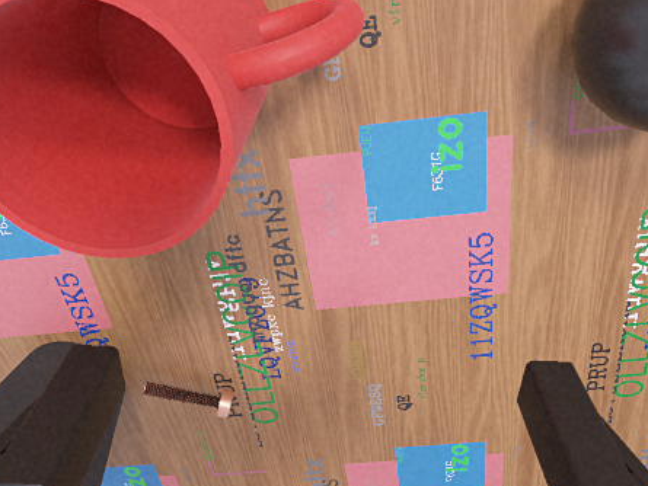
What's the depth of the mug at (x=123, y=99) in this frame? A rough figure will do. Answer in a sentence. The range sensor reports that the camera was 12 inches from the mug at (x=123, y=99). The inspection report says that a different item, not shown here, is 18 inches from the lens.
The z-distance from the camera to the mug at (x=123, y=99) is 12 inches.
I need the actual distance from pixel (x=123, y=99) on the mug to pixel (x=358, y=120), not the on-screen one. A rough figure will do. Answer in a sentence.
Between pixel (x=123, y=99) on the mug and pixel (x=358, y=120), the distance is 5 inches.
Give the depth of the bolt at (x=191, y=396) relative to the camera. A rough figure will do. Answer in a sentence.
The z-distance from the camera to the bolt at (x=191, y=396) is 16 inches.
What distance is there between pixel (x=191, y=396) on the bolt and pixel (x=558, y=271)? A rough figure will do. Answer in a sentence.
A straight line from pixel (x=191, y=396) on the bolt to pixel (x=558, y=271) would be 11 inches long.
